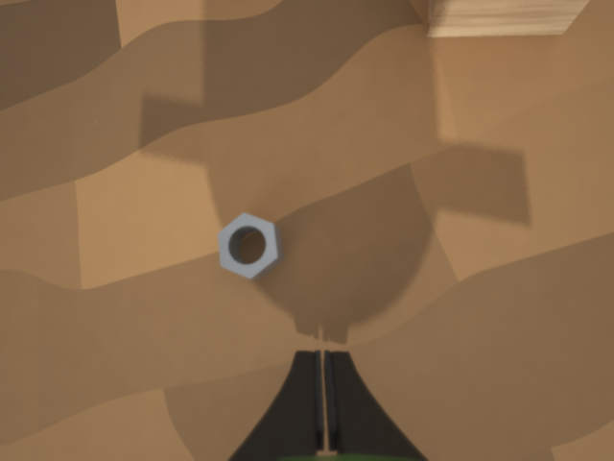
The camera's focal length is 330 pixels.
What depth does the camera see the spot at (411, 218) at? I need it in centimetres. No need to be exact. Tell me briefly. Maybe 11 cm.
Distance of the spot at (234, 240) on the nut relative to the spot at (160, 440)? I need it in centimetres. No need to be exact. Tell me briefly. They're about 7 cm apart.
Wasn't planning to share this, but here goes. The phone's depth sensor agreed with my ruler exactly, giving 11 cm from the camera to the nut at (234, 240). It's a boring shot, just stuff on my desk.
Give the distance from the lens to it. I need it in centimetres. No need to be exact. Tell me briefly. Based on your figure, 11 cm.
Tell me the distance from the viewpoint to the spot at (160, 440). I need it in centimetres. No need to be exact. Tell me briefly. The depth is 11 cm.
